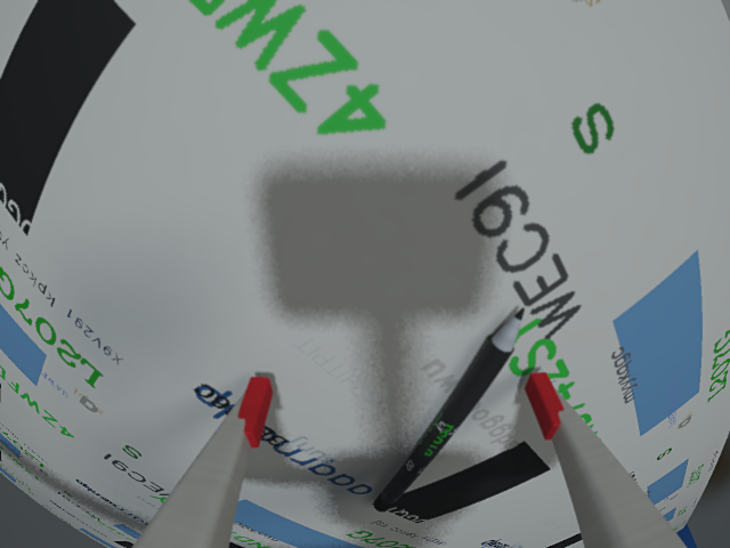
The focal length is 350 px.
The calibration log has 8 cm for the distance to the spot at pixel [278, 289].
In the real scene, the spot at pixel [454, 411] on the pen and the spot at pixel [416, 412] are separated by 1.4 cm, point to point.
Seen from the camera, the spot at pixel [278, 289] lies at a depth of 8 cm.
